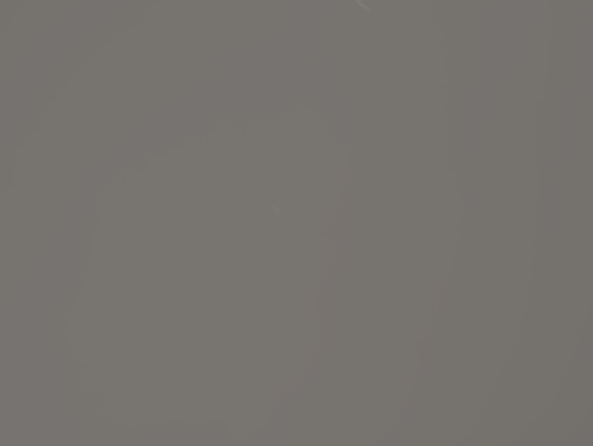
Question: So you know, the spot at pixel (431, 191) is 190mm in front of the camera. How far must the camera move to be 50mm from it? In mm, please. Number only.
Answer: 140

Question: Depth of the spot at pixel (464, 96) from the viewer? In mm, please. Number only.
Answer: 196

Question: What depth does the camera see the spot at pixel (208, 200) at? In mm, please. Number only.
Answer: 183

